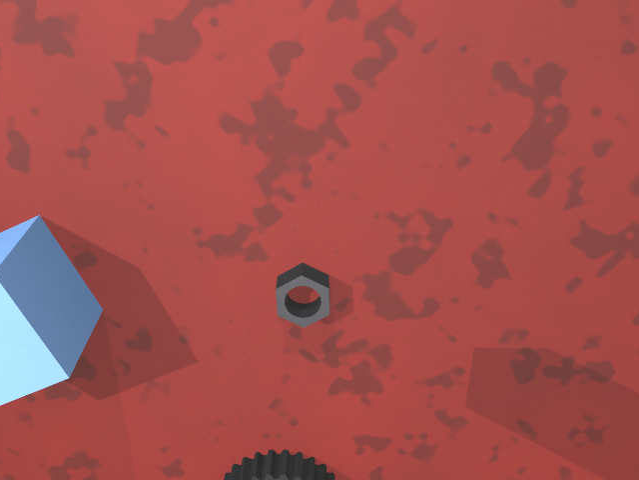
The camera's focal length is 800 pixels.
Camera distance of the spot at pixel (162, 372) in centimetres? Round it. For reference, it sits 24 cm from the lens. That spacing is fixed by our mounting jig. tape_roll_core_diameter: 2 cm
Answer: 24 cm
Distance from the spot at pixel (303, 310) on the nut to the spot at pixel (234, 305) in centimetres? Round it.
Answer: 2 cm
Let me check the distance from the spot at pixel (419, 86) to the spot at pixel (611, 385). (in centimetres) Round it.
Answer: 11 cm
